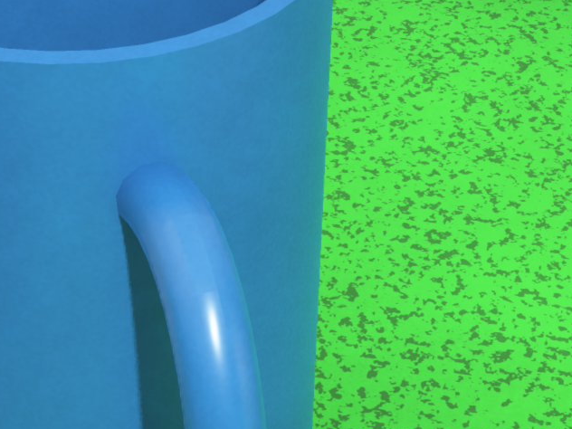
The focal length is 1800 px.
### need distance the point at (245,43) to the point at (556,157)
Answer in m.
0.183

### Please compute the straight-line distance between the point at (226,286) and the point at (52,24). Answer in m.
0.094

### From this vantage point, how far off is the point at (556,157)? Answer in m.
0.399

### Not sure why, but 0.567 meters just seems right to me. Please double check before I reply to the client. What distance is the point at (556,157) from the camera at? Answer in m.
0.399

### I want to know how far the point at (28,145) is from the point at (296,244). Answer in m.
0.049

